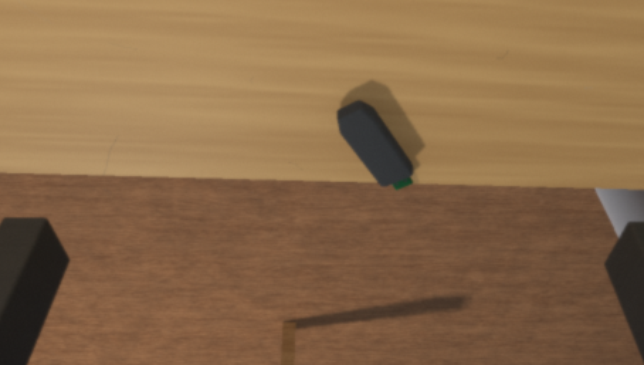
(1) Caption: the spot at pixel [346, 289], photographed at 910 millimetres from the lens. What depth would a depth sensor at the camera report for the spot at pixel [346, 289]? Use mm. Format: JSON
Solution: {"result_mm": 910}
